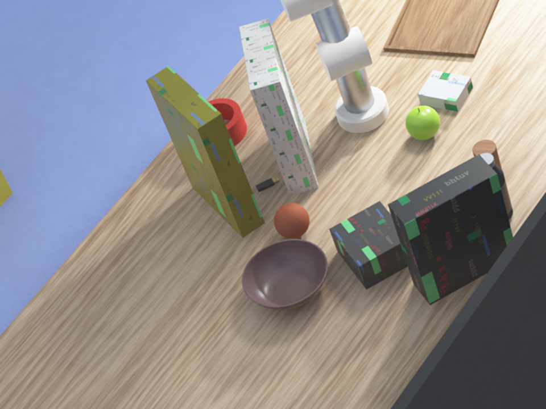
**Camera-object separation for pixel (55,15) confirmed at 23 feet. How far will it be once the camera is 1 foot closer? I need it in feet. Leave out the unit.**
22

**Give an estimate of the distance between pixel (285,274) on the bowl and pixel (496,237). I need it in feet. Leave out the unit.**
1.8

